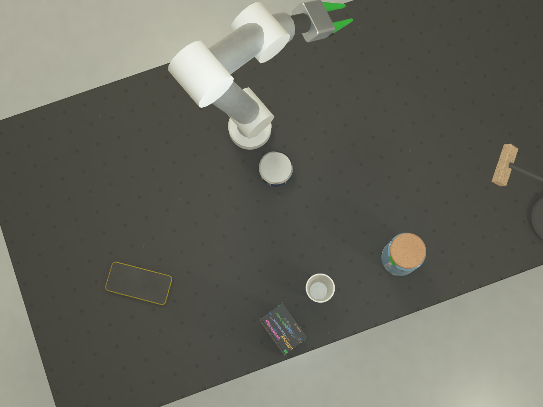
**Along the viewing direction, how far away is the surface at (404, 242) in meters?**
1.94 metres

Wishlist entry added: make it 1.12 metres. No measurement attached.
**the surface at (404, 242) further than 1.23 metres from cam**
Yes

